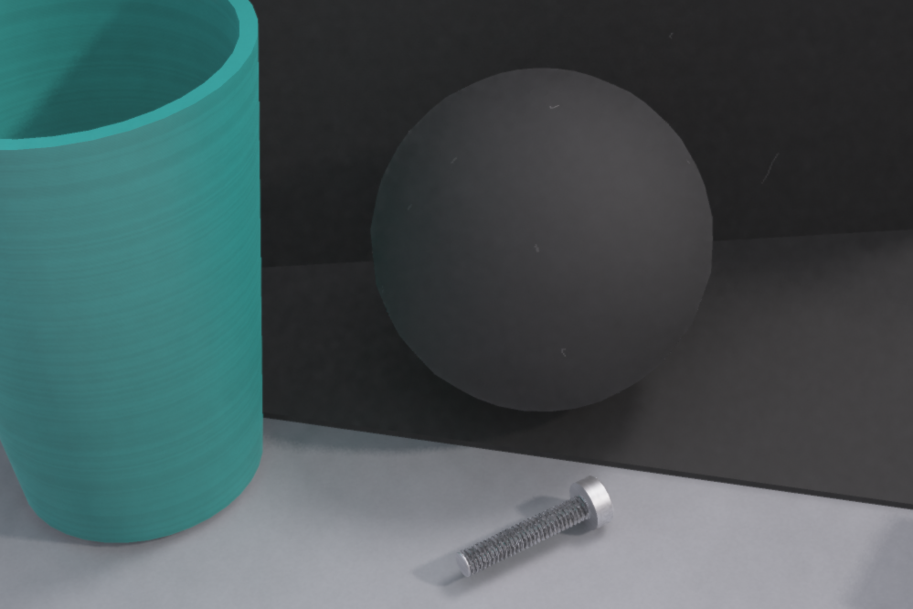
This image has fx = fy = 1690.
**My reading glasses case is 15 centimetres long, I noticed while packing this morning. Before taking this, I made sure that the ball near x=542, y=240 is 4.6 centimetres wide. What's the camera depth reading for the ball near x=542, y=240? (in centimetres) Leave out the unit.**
21.3

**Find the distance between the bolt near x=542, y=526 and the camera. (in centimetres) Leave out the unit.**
22

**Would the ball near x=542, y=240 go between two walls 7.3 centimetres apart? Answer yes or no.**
Yes.

